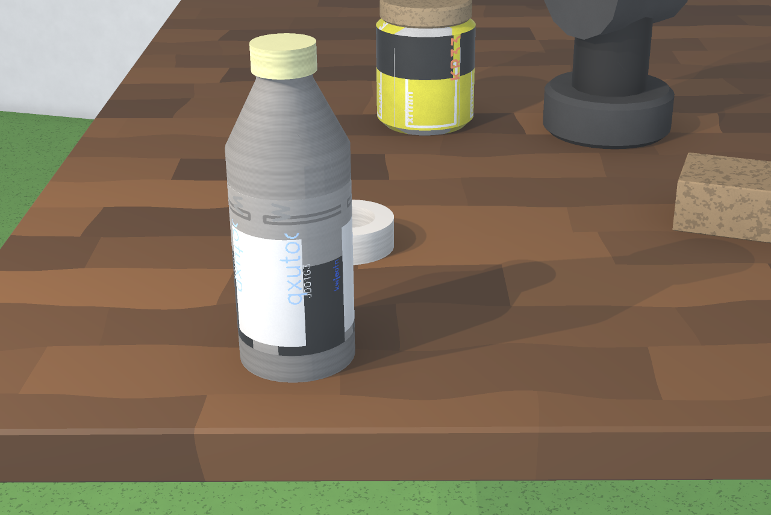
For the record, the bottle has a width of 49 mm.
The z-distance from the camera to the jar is 731 mm.
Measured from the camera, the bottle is 448 mm away.
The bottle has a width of 49 mm.
